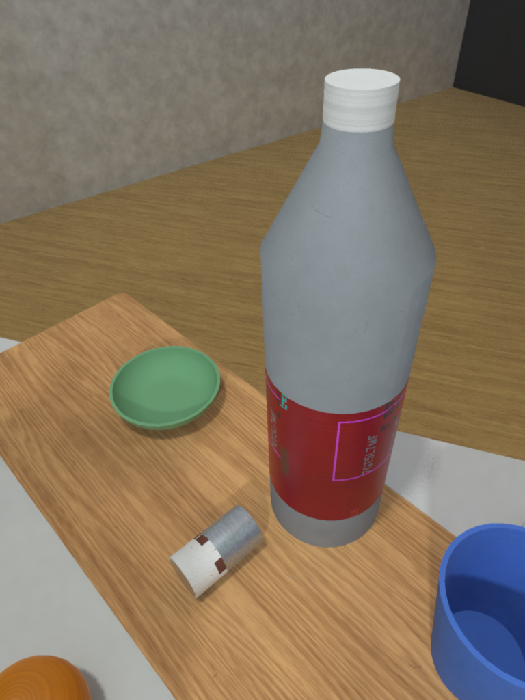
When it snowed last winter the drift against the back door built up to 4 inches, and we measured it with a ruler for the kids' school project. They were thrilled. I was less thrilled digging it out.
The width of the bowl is 4 inches.
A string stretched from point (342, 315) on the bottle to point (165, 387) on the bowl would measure 12 inches.
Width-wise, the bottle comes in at 3 inches.
